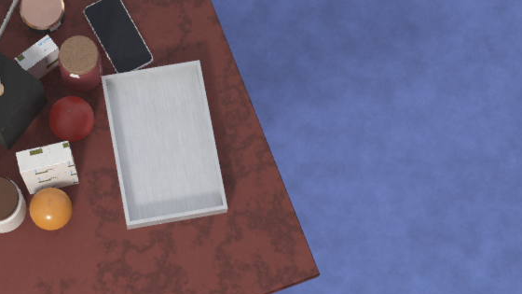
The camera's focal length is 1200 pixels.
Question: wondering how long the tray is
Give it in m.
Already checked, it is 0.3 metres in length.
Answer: 0.3 metres, going by the figure you gave.

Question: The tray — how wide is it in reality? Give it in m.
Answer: 0.19 metres

